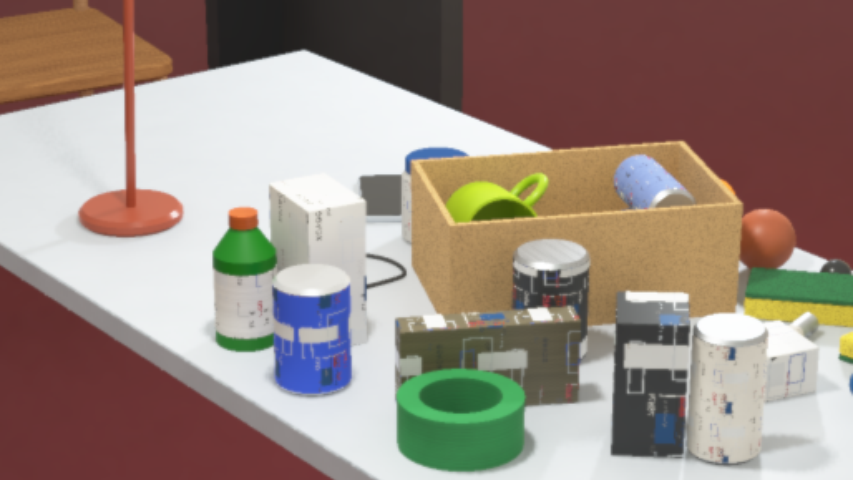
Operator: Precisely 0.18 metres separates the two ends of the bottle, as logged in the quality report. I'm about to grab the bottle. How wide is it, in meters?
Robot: 0.07
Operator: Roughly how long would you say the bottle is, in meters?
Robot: 0.18
